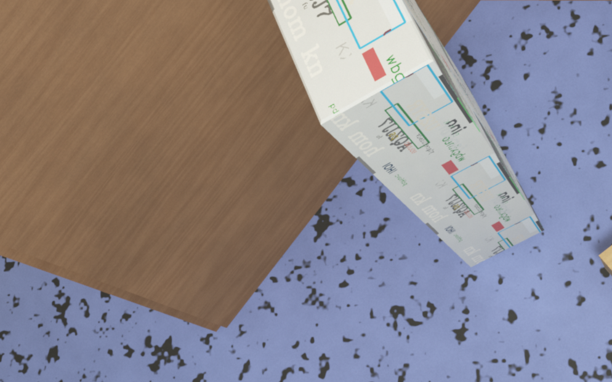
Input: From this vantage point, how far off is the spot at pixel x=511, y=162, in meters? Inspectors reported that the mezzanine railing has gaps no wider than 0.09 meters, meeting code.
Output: 0.45
